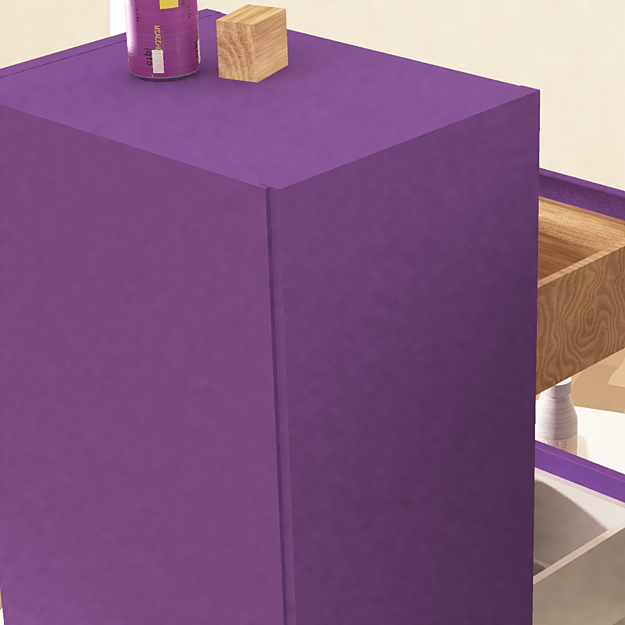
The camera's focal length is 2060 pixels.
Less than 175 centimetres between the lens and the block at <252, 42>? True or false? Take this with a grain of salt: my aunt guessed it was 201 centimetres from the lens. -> true
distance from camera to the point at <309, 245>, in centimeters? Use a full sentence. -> Along the camera's viewing axis, the point at <309, 245> is 133 centimetres out.
